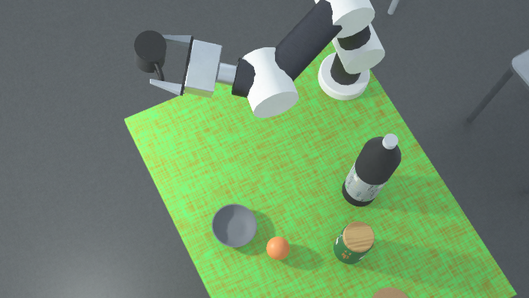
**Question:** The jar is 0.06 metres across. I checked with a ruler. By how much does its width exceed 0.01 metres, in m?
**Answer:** 0.05 metres

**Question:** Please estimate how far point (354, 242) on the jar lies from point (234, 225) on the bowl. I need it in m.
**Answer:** 0.24 metres

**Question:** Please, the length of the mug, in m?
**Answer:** 0.07 metres

